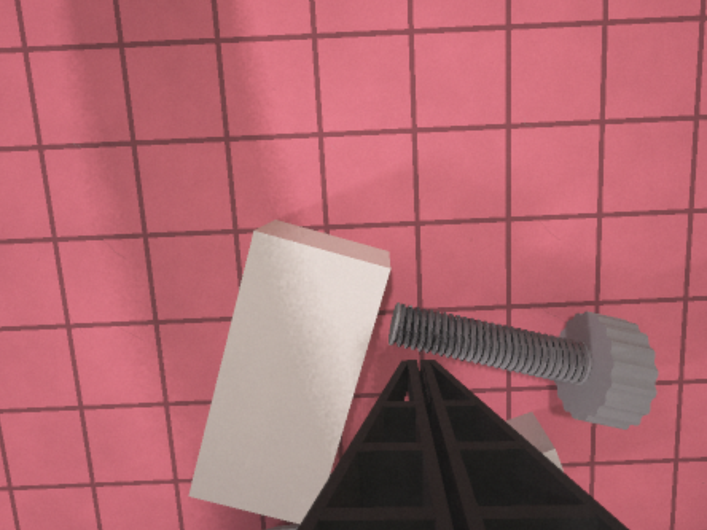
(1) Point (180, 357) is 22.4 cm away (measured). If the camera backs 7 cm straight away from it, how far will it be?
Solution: 29.4 cm.
